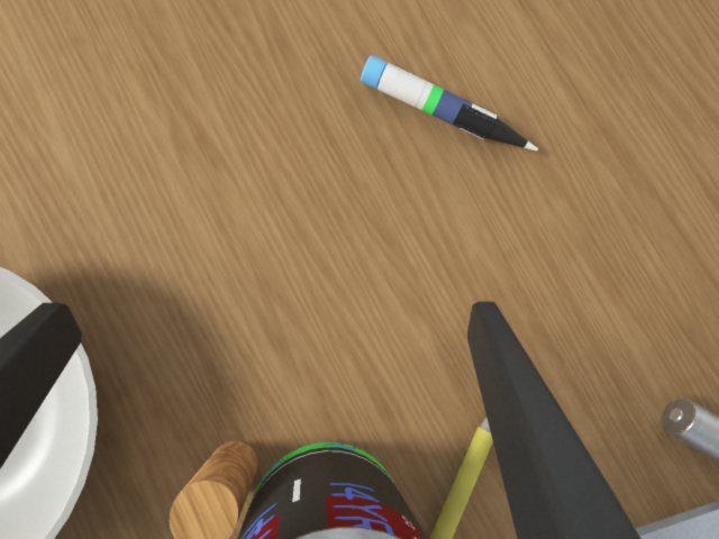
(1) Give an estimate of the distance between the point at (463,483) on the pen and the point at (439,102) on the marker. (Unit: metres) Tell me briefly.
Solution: It's about 0.196 m.
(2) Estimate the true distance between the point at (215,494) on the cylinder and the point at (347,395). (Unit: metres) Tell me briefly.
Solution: They're about 0.085 m apart.
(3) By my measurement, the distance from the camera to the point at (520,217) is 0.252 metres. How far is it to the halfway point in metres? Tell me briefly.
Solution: Going by the figure you gave, it's 0.126 m.
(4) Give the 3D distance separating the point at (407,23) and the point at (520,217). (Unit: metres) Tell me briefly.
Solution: It comes to 0.132 m.
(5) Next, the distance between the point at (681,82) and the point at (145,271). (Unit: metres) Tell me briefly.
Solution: I get 0.332 m.
